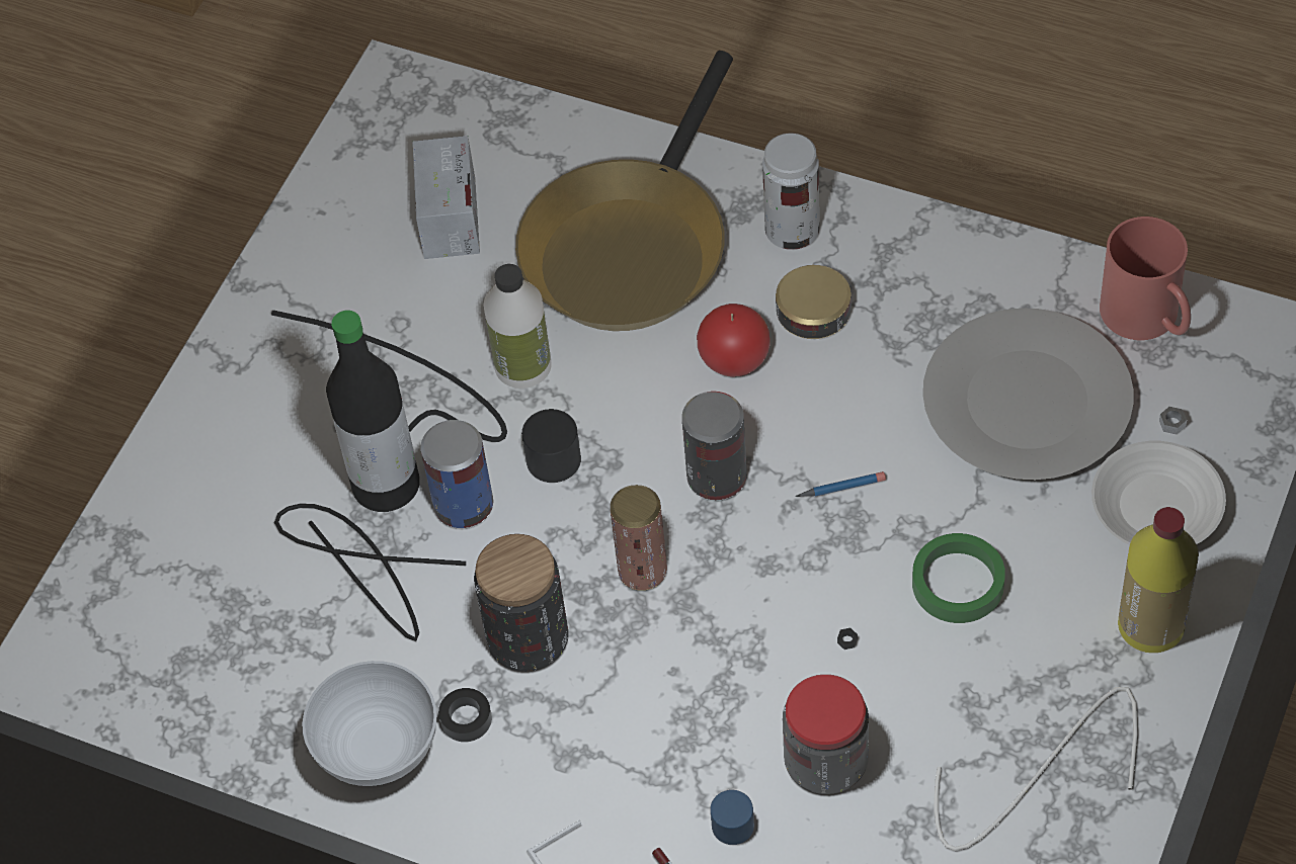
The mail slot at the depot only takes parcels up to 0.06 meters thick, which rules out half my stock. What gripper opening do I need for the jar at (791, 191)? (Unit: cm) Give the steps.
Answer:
Distance from the camera: about 322.9 cm
Edge pixels: (764, 192), (818, 191)
Size in pixels = sqrt((818 - 764)^2 + (192 - 191)^2) = 54 px
Focal length: about 2860 px
Actual size = distance from the camera * size in pixels / focal length = 322.9 * 54 / 2860 = 6.1 cm
